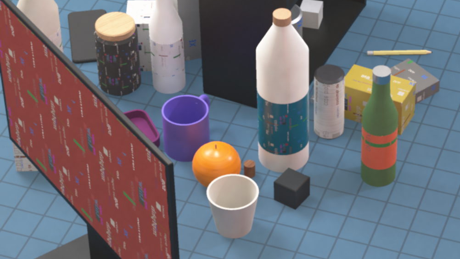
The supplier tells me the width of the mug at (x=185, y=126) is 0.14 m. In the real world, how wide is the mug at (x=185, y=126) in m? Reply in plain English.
According to the information above, 0.14 m.
